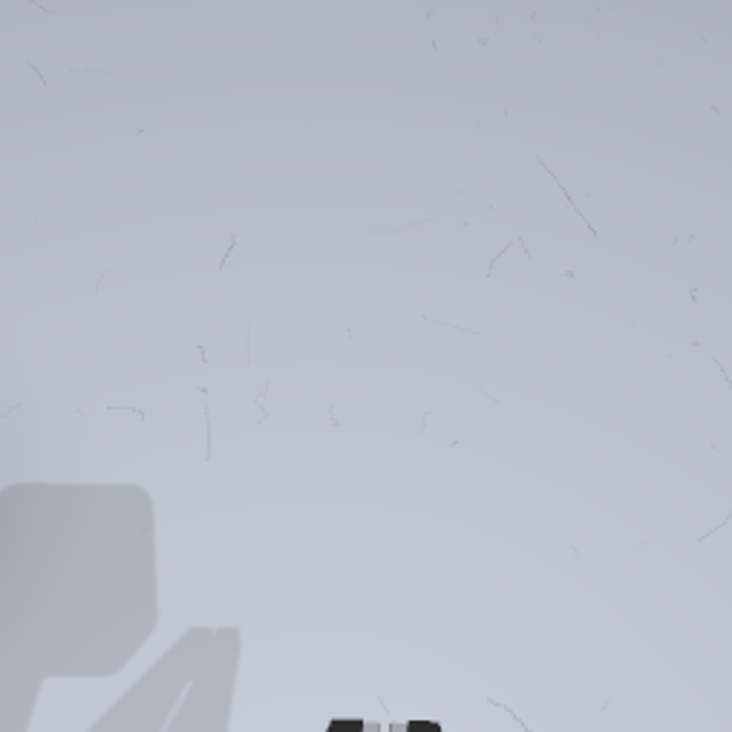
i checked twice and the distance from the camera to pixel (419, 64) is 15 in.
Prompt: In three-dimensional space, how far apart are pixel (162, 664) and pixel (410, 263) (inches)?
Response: 5.7

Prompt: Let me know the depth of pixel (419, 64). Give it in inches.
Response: 15

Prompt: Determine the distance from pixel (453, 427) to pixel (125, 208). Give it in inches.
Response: 5.2

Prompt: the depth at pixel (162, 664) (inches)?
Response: 9.2

